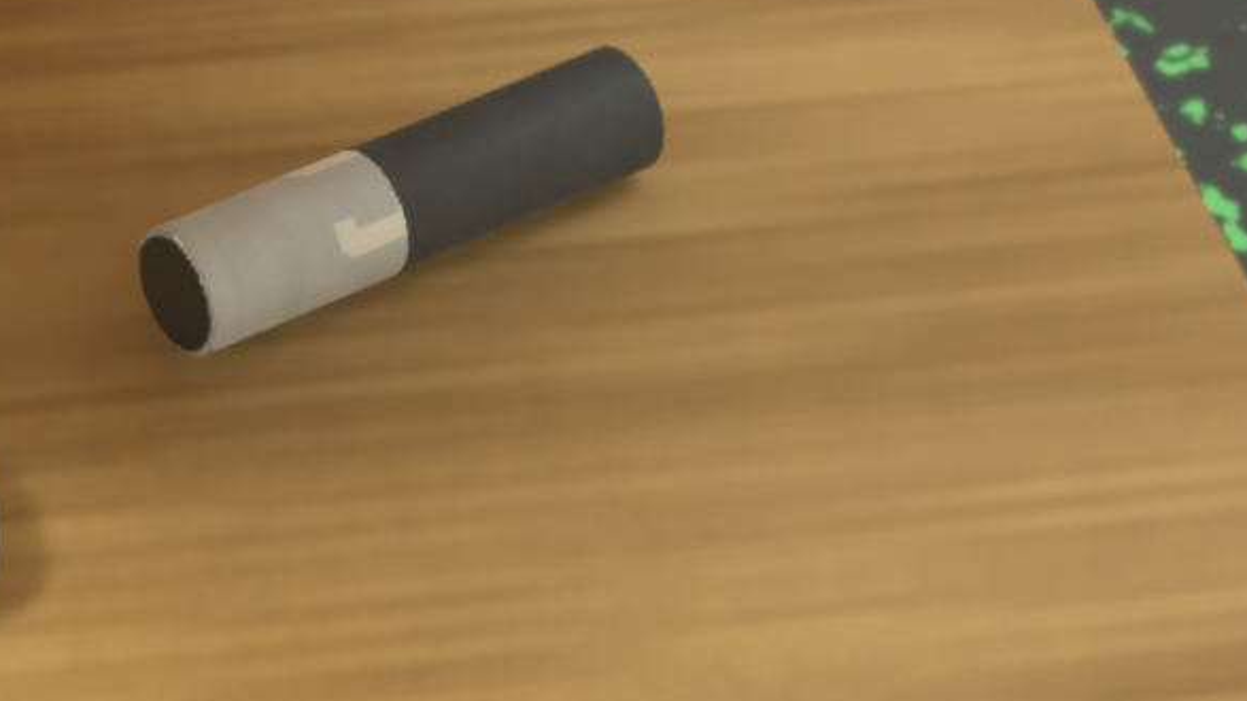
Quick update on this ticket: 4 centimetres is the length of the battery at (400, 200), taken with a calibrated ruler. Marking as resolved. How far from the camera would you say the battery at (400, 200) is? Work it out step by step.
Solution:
Real size = 4.0 cm (from the question)
Endpoints: (150, 303), (655, 95)
Apparent size = sqrt((655 - 150)^2 + (303 - 95)^2) = 546 px
Focal length: about 4740 px
Depth = focal length * real size / apparent size = 4740 * 4.0 / 546 = 34.7 cm
